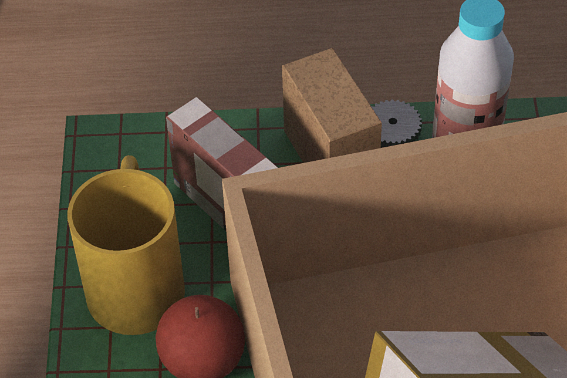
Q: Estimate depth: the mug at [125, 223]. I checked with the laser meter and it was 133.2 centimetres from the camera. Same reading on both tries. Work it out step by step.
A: Distance from the camera ~ 133.2 cm (your figure)
Answer: 133.2 cm
